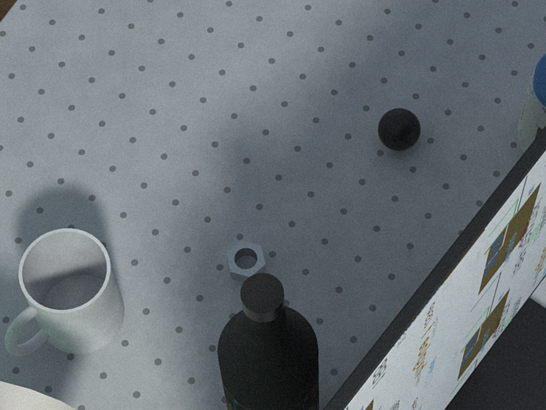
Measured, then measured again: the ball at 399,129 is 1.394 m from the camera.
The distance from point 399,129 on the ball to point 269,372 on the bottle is 0.357 m.
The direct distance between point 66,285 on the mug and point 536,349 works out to 0.421 m.
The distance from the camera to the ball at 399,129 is 1.394 m.
